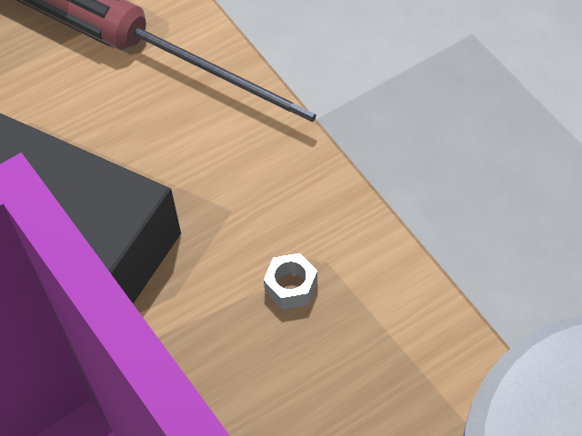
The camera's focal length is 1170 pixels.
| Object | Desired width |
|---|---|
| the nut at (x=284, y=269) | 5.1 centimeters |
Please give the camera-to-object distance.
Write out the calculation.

Physical size: about 1.8 cm
Edges: (264, 285), (317, 276)
Size in the image = sqrt((317 - 264)^2 + (285 - 276)^2) = 54 px
Depth = focal length * physical size / size in the image = 1170 * 1.8 / 54 = 39.0 cm
